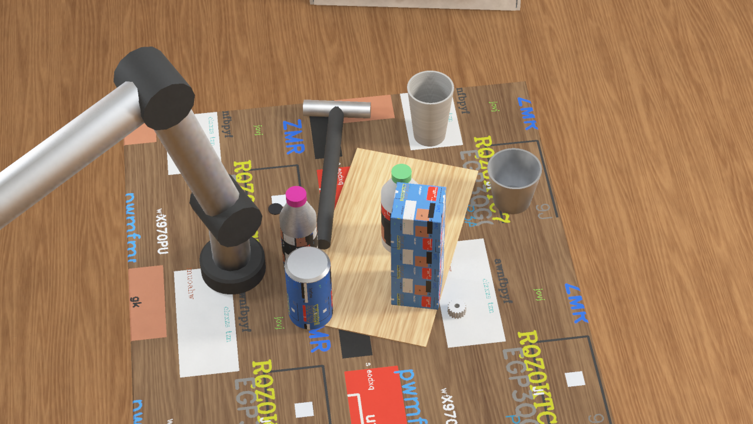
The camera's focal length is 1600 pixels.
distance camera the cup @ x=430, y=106 Maybe 8.2 feet.
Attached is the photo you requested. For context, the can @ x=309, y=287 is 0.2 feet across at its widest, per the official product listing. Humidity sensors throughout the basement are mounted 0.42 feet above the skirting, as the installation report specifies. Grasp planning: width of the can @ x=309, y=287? 0.2 feet wide.
